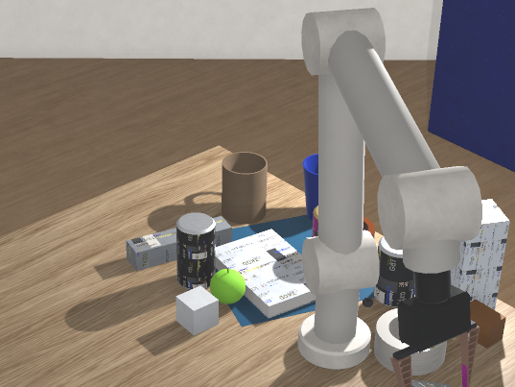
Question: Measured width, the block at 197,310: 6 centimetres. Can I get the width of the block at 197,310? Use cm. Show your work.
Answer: Actual span = 6.0 cm (as stated)
There's nothing to calculate: the width is 6.0 cm.
